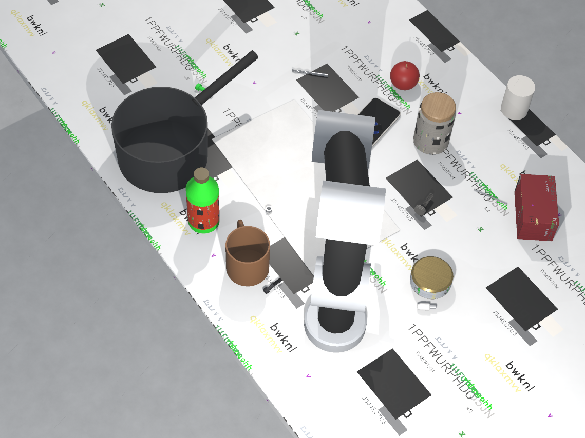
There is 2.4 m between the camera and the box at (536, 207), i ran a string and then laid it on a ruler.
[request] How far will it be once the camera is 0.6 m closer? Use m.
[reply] 1.8
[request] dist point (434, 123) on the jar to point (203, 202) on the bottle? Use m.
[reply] 0.52
